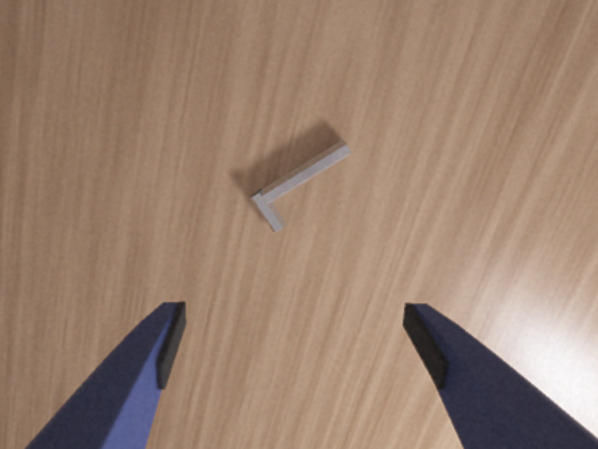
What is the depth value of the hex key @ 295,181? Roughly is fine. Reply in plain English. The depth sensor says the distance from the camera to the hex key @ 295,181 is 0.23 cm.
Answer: Roughly 0.23 meters. The 0.23 cm figure must have the wrong number or unit.
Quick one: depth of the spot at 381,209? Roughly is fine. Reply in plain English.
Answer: I'd estimate 0.25 meters.
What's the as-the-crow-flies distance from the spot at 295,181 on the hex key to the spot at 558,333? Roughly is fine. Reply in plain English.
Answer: My estimate is 0.21 meters.
